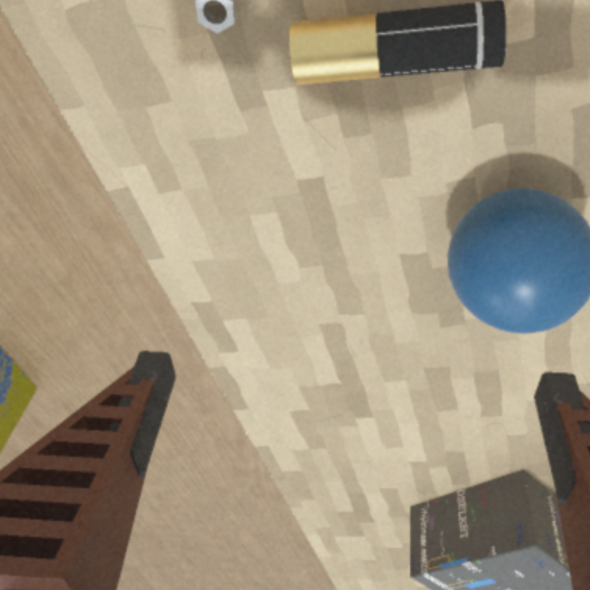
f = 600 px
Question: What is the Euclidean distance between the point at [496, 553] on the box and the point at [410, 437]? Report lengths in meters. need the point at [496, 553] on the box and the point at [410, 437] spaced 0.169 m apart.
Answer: ~0.083 m

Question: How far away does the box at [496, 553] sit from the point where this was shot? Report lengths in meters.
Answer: ~0.366 m

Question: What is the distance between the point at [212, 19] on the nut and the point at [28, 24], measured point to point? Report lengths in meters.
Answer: ~0.072 m

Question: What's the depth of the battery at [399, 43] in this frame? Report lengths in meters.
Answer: ~0.184 m

